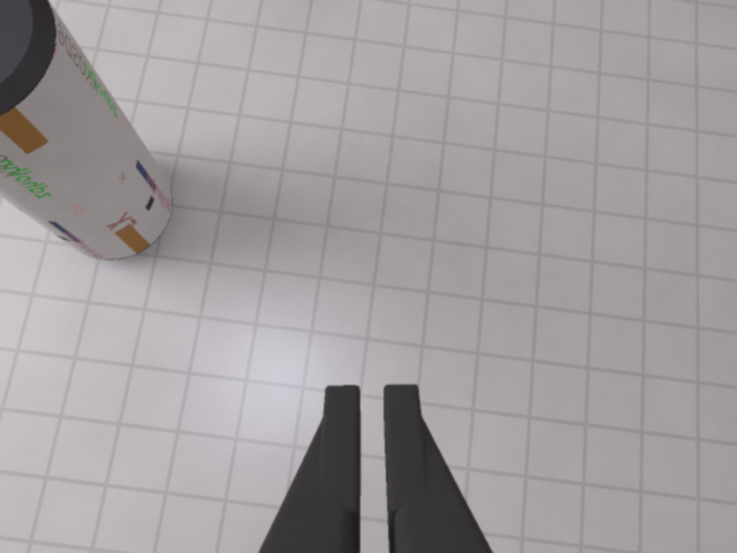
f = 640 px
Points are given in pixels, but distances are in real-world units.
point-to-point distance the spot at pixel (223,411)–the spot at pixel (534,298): 15cm.
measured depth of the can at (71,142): 20cm.
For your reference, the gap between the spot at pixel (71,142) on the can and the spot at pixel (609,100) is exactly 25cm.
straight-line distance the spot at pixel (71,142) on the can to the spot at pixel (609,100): 25cm.
